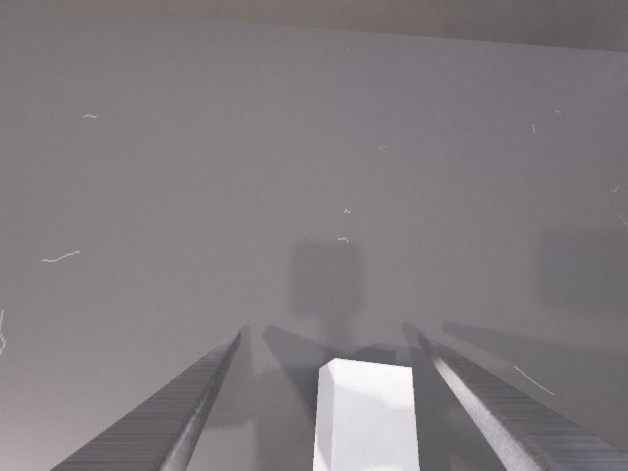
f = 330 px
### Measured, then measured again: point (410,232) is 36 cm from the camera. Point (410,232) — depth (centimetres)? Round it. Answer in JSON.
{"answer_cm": 36}

